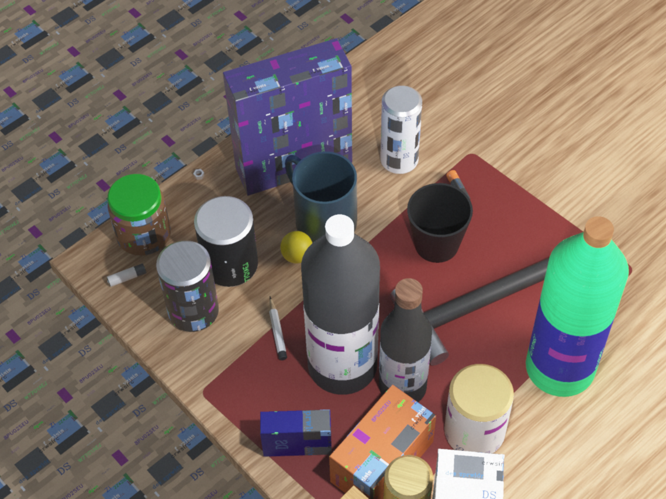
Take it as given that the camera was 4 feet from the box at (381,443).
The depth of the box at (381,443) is 4 feet.
